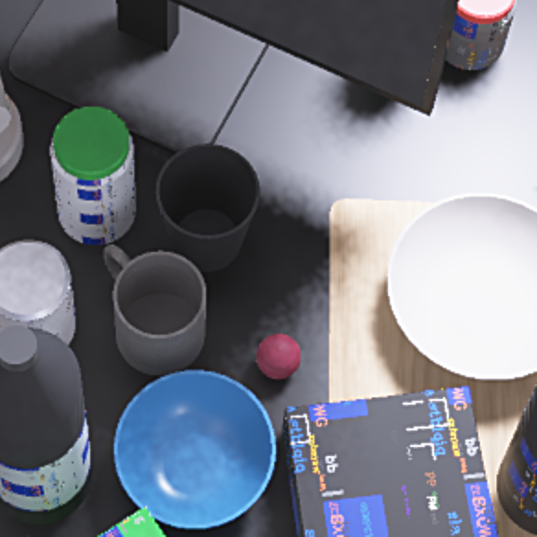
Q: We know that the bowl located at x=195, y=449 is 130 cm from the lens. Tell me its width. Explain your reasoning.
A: Depth ≈ 130.0 cm (as stated)
Endpoints: (139, 505), (251, 393)
Size in pixels = √((251 - 139)² + (505 - 393)²) = 158 px
Focal length ≈ 1980 px
True size = depth · size in pixels / focal length = 130.0 · 158 / 1980 = 10.4 cm
